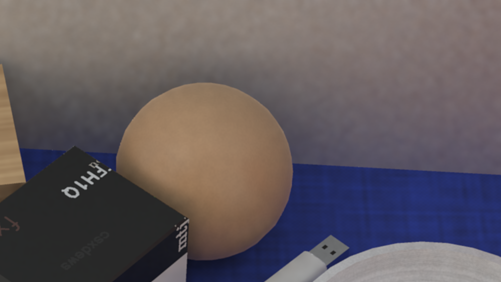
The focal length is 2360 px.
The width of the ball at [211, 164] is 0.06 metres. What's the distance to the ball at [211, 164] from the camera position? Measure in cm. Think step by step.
Physical span ≈ 6.0 cm, as given
Edge pixels: (156, 97), (267, 232)
Span in pixels = √((267 − 156)² + (232 − 97)²) = 175 px
Depth = focal length × physical span ÷ span in pixels = 2360 × 6.0 ÷ 175 = 80.9 cm
